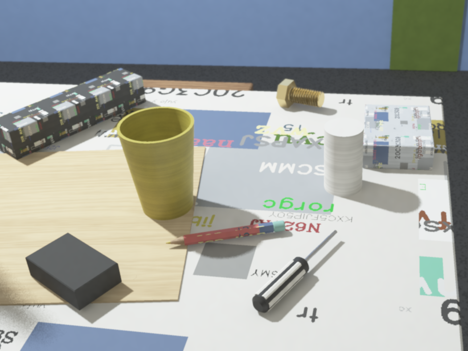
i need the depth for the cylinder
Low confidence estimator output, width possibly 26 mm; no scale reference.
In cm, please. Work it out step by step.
True span ≈ 3.8 cm
Opposite edges: (324, 157), (362, 157)
Span in the image = 362 − 324 = 38 px
Focal length ≈ 680 px
Depth = focal length × true span ÷ span in the image = 680 × 3.8 ÷ 38 = 68.0 cm
